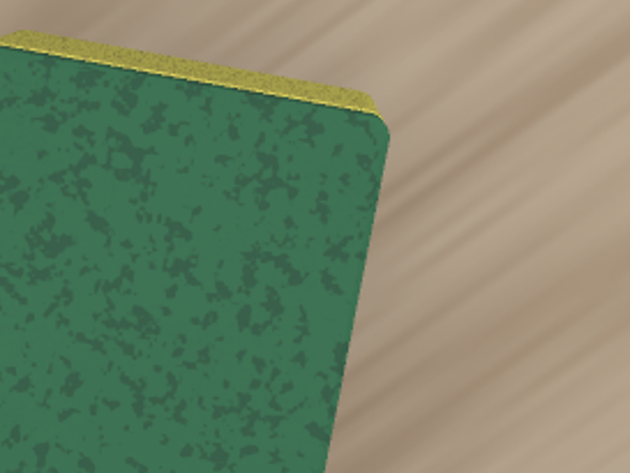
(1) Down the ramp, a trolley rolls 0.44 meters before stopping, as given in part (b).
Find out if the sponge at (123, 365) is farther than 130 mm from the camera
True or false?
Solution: true
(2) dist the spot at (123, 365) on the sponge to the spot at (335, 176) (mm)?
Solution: 40 mm
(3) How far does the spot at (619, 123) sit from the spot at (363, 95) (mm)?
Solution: 44 mm
